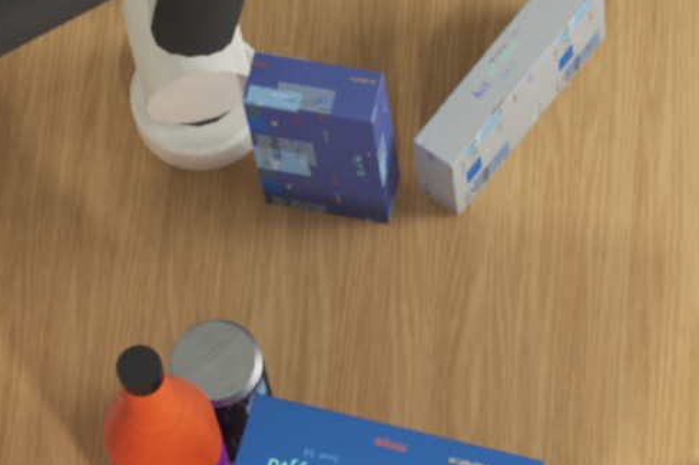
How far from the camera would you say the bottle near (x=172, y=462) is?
About 271 centimetres from the camera.
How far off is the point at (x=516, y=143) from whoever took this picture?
Roughly 300 centimetres from the viewpoint.
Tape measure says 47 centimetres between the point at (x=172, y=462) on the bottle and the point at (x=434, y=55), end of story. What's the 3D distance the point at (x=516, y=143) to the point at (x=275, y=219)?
I get 19 centimetres.
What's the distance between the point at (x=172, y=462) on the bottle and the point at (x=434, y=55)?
I get 47 centimetres.
